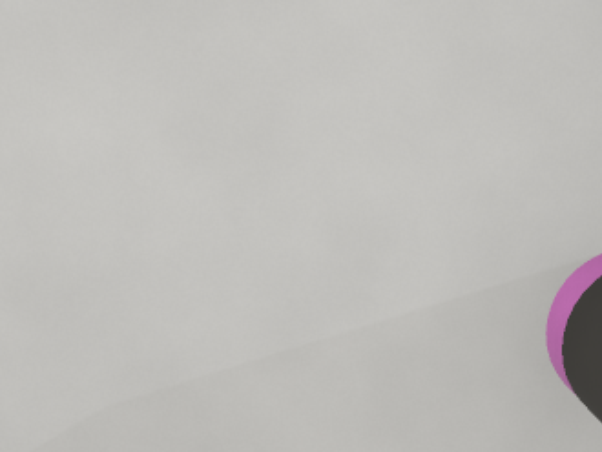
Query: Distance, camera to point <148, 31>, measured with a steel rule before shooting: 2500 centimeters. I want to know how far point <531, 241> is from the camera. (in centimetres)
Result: around 25.1 centimeters
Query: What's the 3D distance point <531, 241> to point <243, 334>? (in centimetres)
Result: around 7.8 centimeters
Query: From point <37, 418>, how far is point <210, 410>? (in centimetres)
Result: around 4.5 centimeters
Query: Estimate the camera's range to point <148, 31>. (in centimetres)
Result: 2500 centimeters can't be right. It looks like about 24 centimeters.
